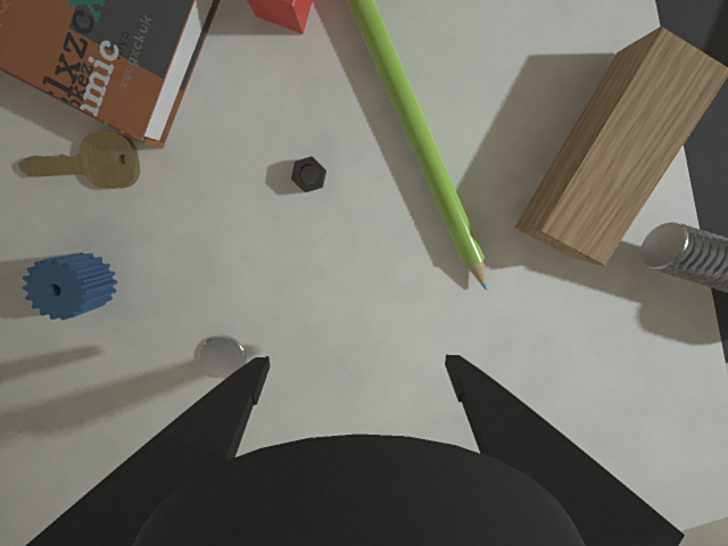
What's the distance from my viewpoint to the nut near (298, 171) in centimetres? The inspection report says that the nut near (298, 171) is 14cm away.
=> 14
